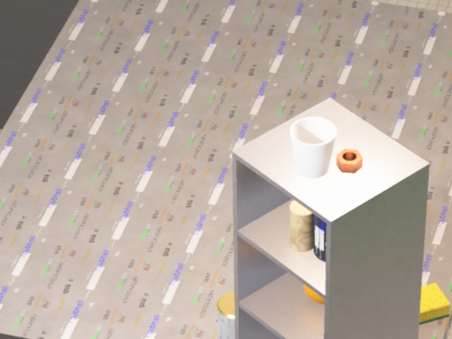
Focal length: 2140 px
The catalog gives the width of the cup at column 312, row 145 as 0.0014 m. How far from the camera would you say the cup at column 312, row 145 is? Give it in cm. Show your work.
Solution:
0.0014 m can't be right, so I'll go by the picture.
Physical span ≈ 6.4 cm
Opposite edges: (293, 147), (332, 147)
Apparent span = 332 − 293 = 39 px
Depth = focal length × physical span / apparent span = 2140 × 6.4 / 39 = 351.2 cm
